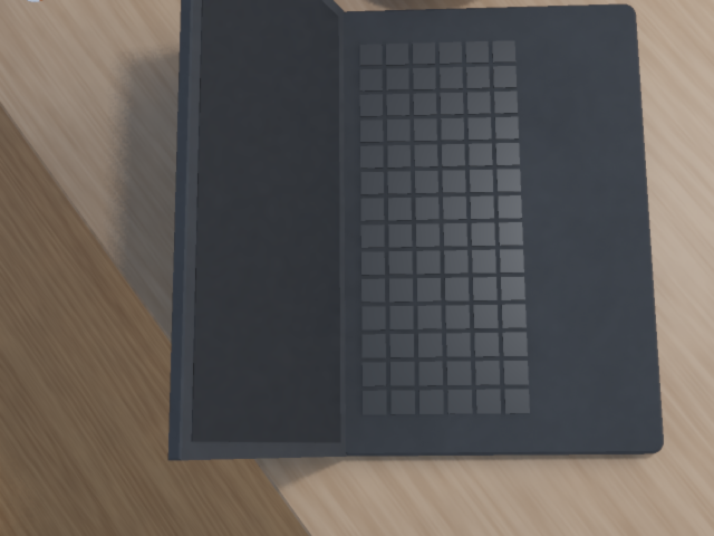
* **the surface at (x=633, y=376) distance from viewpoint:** 643 mm.
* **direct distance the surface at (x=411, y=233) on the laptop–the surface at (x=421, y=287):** 38 mm.
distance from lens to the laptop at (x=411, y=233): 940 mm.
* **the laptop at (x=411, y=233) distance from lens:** 940 mm.
